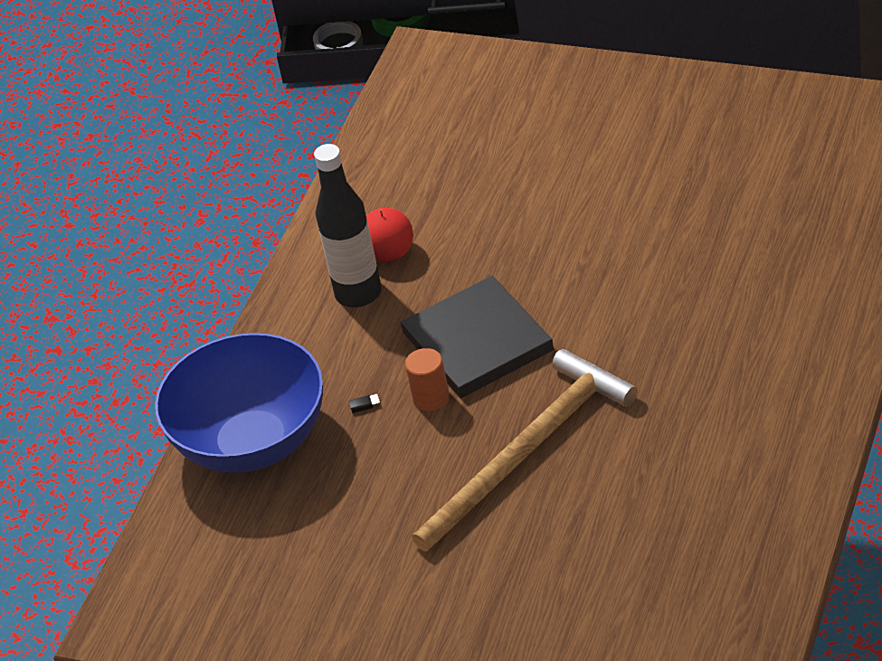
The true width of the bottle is 6 centimeters.
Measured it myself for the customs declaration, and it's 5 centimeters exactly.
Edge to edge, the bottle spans 5 centimeters.
